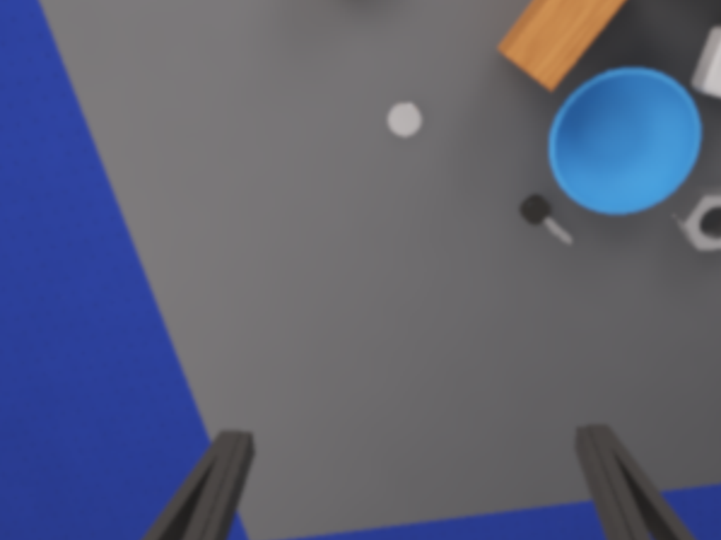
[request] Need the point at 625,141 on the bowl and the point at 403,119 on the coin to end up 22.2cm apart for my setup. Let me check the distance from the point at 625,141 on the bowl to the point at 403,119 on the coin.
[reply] 15.1cm
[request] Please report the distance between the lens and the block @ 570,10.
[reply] 29.9cm
